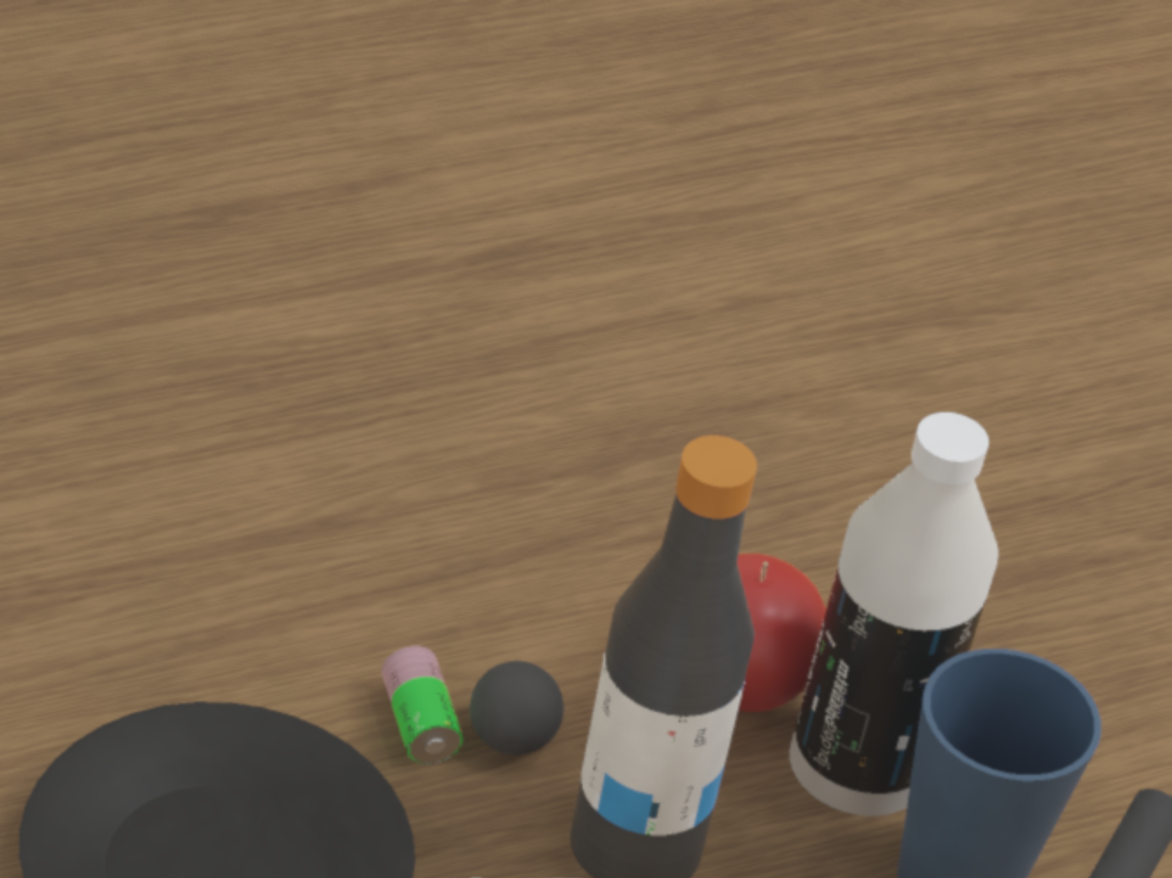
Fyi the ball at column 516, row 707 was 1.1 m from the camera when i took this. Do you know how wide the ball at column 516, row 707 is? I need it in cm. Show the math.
Distance from the camera = 110.0 cm (your figure)
Opposite edges: (483, 674), (550, 741)
Span in the image = √((550 - 483)² + (741 - 674)²) = 95 px
Focal length ≈ 3410 px
Real span = distance from the camera × span in the image / focal length = 110.0 × 95 / 3410 = 3.1 cm
